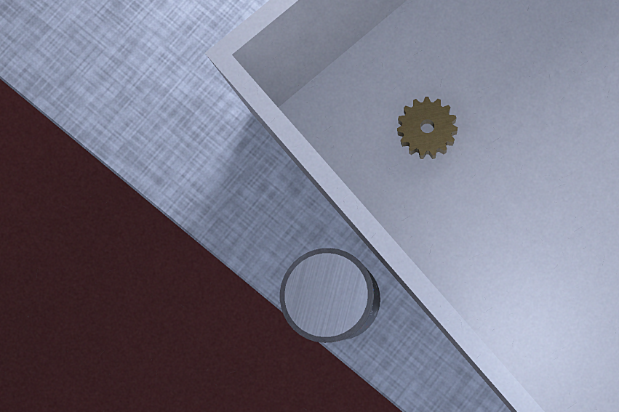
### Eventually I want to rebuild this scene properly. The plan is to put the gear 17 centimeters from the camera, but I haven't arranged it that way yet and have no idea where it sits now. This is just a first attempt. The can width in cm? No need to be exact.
The true width of the can is 7 centimeters.

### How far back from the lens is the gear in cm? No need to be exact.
The range from the camera to the gear is 74 centimeters.

